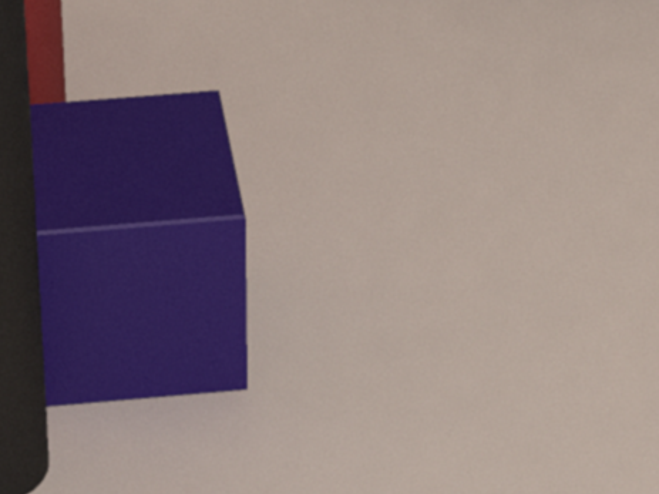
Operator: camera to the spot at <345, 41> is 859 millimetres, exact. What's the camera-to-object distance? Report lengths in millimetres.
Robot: 859
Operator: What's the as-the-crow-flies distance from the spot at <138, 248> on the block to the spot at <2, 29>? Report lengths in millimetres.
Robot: 80
